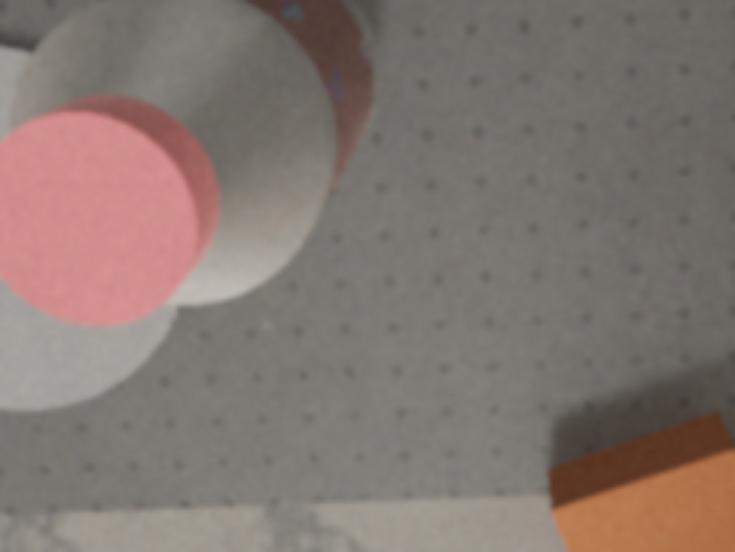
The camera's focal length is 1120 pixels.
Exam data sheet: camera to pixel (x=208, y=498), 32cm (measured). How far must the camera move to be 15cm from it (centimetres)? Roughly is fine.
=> That comes to 17cm.
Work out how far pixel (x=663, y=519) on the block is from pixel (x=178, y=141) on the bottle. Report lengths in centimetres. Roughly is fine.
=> 18cm
